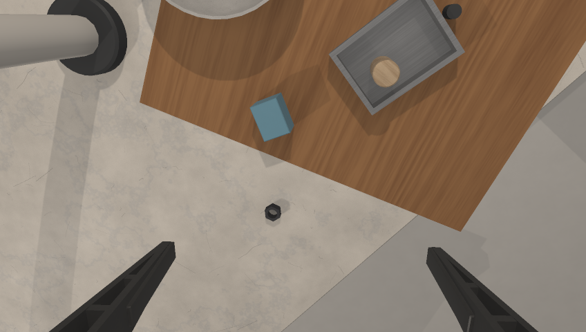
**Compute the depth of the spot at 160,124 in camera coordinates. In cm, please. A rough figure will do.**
It's about 48 cm away.

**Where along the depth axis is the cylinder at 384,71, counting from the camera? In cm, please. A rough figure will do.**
The camera is 37 cm from the cylinder at 384,71.

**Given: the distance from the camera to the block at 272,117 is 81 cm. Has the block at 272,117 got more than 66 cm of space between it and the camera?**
Yes.

